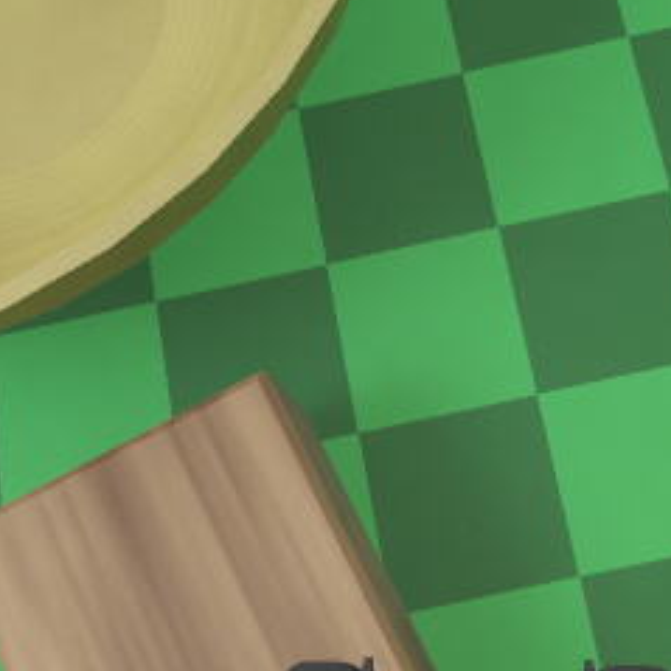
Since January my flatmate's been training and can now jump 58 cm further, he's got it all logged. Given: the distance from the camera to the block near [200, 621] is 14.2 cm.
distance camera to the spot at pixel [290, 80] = 13.6 cm
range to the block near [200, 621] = 14.2 cm
